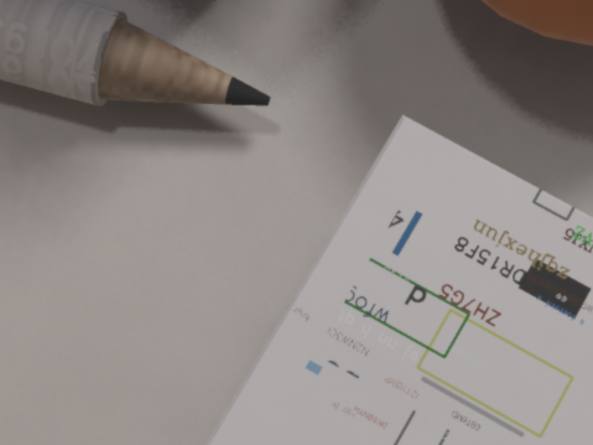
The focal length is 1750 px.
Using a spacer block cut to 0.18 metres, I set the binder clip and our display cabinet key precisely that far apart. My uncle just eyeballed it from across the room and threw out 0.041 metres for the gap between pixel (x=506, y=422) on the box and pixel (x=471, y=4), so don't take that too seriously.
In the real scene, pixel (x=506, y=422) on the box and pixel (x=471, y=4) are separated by 0.094 metres, point to point.
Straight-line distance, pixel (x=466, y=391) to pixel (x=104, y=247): 0.081 metres.
